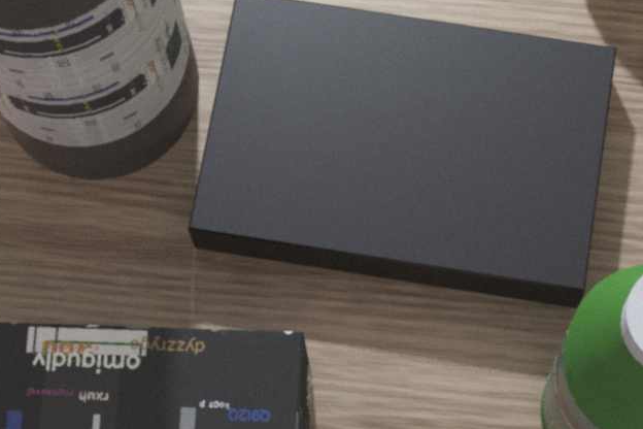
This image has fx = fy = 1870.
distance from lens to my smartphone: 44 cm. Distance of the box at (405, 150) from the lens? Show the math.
Real size: about 9.7 cm
Edges: (383, 277), (423, 18)
Size in pixels = sqrt((423 - 383)^2 + (277 - 18)^2) = 262 px
Distance from the camera = focal length * real size / size in pixels = 1870 * 9.7 / 262 = 69.2 cm
